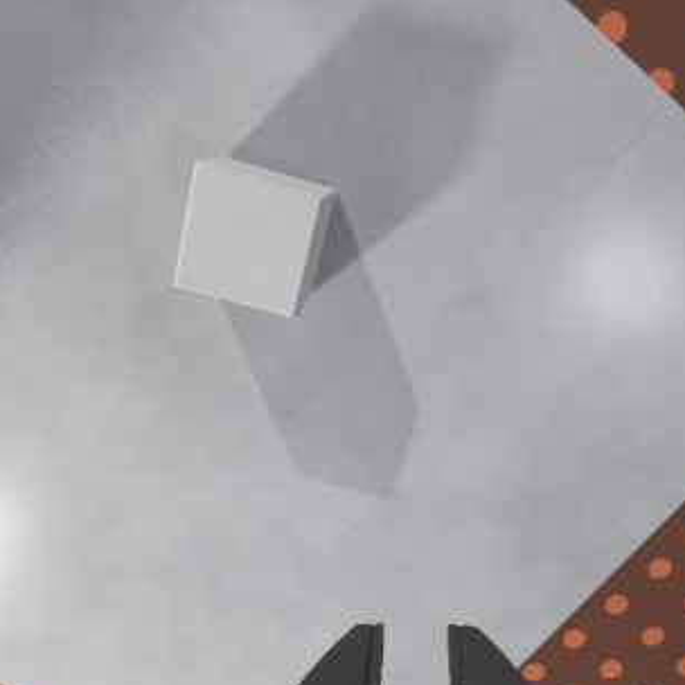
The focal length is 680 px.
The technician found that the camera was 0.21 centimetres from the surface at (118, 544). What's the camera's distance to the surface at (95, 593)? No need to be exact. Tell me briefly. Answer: Roughly 31 centimetres.
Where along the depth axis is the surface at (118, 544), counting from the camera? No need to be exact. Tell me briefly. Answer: 0.21 centimetres can't be right. It looks like about 30 centimetres.
